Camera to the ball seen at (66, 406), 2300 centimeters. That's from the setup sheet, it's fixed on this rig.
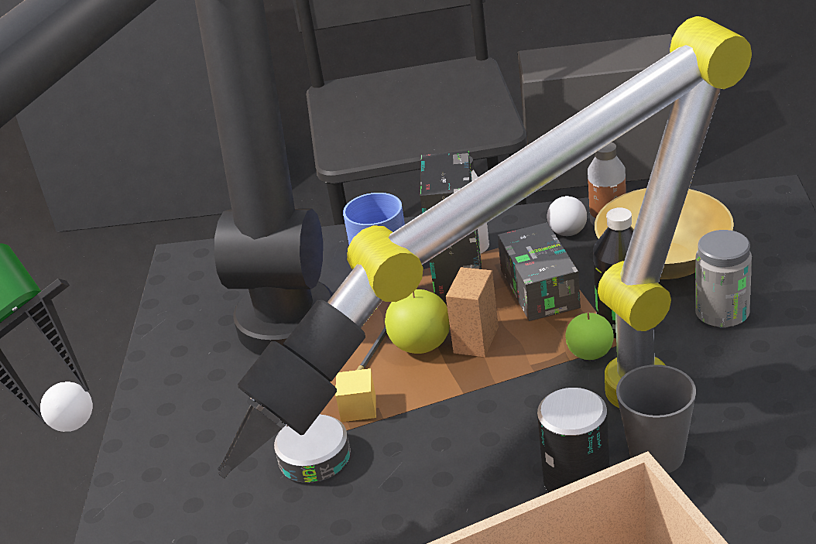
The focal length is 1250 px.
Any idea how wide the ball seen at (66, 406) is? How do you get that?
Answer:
2300 centimeters can't be right, so I'll go by the picture.
Depth ~ 106.7 cm
Edge pixels: (40, 407), (91, 407)
Size in pixels = 91 - 40 = 51 px
True size = depth * size in pixels / focal length = 106.7 * 51 / 1250 = 4.4 cm
